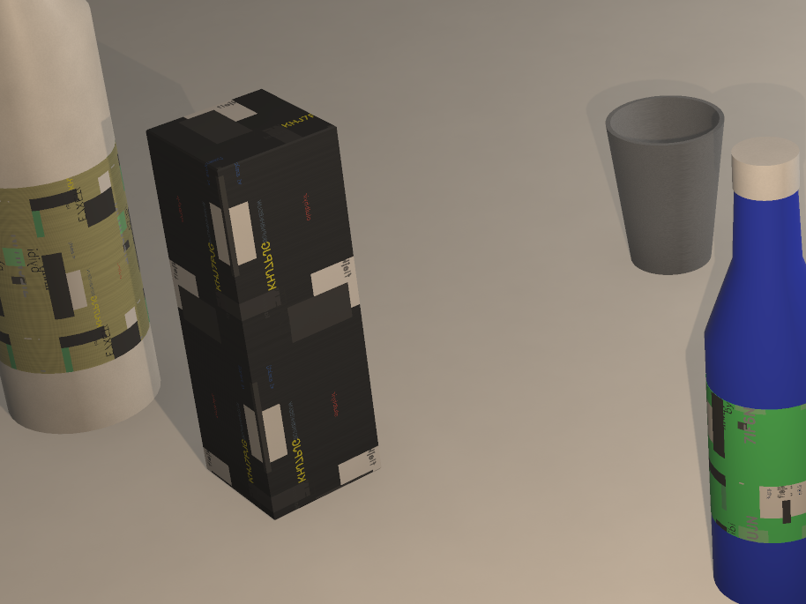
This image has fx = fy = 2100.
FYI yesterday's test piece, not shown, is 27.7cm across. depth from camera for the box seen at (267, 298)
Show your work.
True size ~ 9.6 cm
Edge pixels: (180, 320), (357, 288)
Size in pixels = sqrt((357 - 180)**2 + (320 - 288)**2) = 180 px
Distance from the camera = focal length * true size / size in pixels = 2100 * 9.6 / 180 = 112.0 cm
